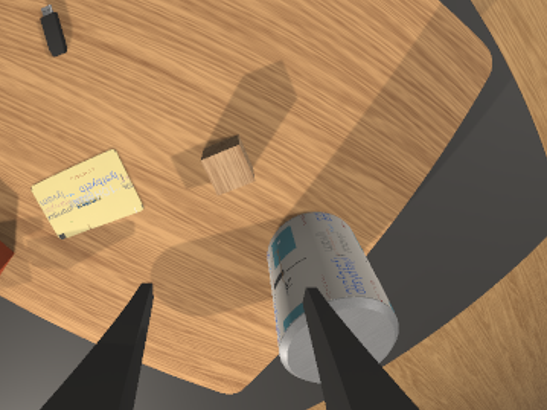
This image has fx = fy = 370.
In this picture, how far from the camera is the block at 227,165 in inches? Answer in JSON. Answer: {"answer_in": 9.3}
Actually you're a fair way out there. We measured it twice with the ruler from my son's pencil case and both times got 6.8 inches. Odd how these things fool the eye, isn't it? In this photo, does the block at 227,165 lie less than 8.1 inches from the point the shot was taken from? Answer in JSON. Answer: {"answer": true}
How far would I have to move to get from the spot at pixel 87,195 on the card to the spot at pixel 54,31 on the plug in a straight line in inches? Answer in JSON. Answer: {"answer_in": 3.8}
